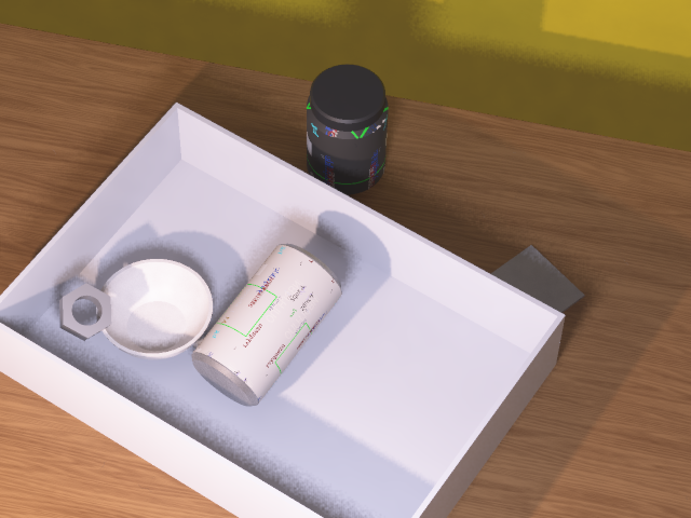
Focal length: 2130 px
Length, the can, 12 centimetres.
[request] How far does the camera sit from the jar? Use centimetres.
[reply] Approximately 159 centimetres
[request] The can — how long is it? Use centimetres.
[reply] 12 centimetres
